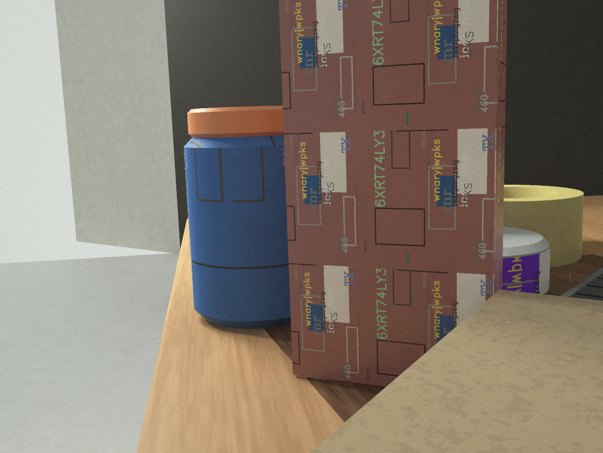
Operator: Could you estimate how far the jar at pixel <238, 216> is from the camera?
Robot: 0.33 m
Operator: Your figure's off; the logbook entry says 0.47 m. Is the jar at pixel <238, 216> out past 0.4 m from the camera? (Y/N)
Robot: Y
